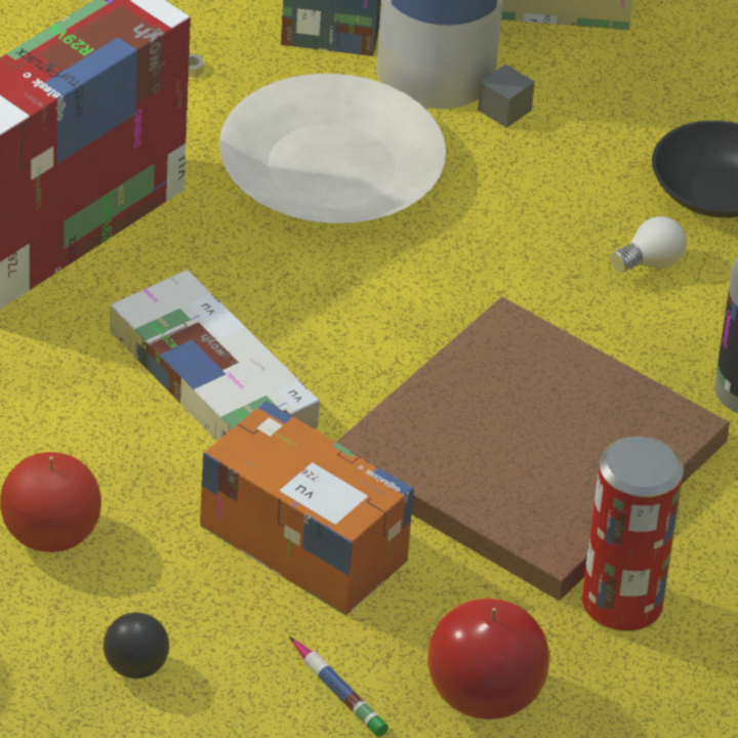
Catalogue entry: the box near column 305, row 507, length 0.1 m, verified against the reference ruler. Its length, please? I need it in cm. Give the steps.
True size = 10.0 cm (given)
So the length is 10.0 cm.
